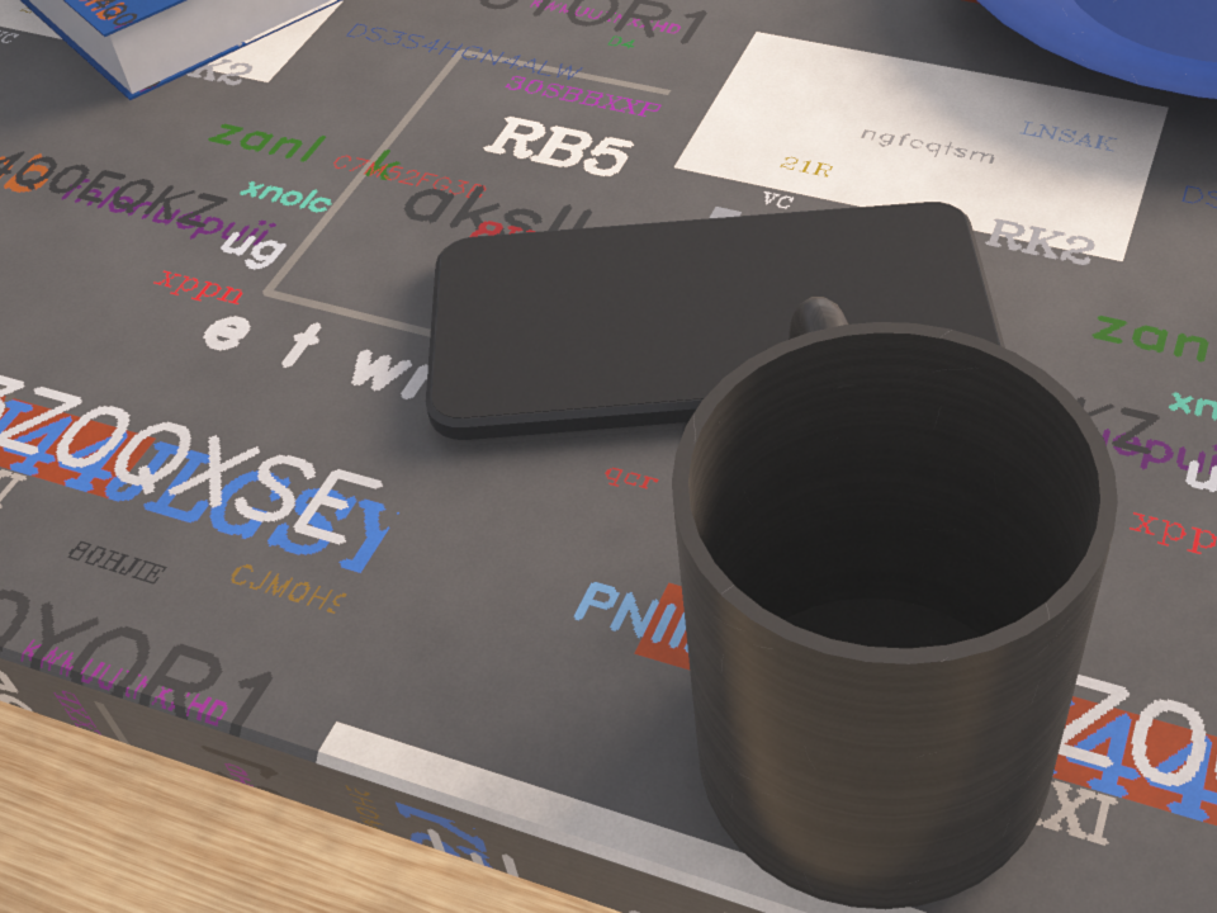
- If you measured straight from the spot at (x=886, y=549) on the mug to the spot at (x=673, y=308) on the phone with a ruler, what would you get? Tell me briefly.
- Roughly 112 millimeters.
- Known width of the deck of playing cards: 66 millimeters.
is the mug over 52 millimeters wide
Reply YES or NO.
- YES
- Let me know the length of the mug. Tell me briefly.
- Around 120 millimeters long.
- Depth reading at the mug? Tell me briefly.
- Depth: 352 millimeters.
